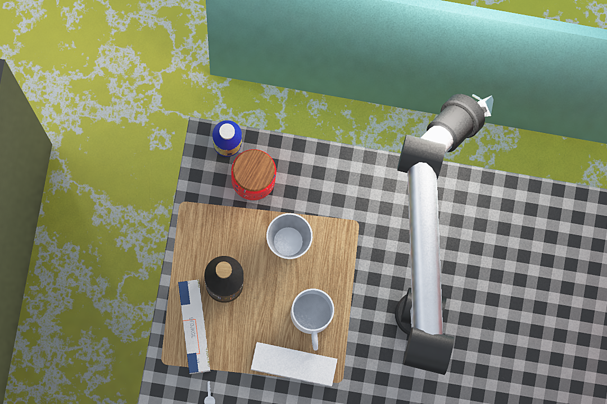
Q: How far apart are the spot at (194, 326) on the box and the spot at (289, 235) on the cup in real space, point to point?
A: 0.9 feet.
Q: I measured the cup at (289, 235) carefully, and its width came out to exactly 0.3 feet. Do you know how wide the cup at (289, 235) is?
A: 0.3 feet.
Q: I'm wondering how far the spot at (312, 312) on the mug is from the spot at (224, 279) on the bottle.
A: 1 foot.
